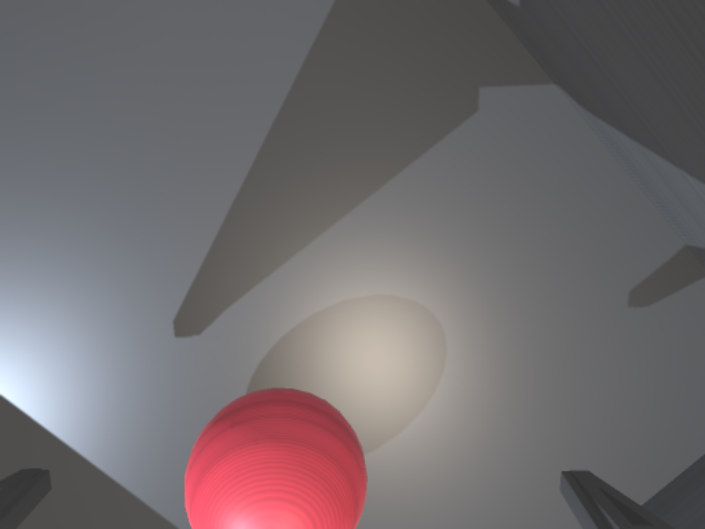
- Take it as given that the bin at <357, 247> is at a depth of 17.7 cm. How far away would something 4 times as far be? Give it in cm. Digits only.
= 70.8
